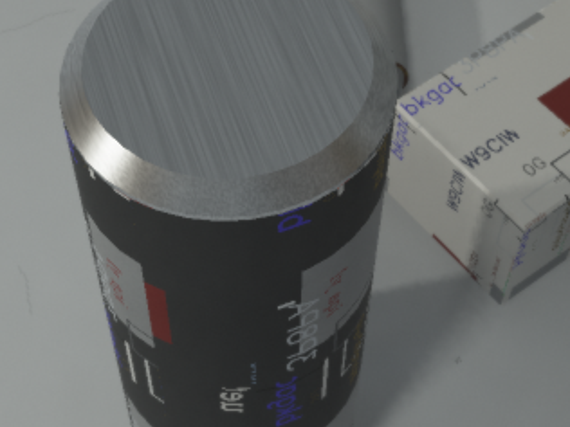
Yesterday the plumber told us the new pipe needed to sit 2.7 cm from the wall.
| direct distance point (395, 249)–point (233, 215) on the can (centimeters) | 15.5 |
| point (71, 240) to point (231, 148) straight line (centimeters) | 15.7 |
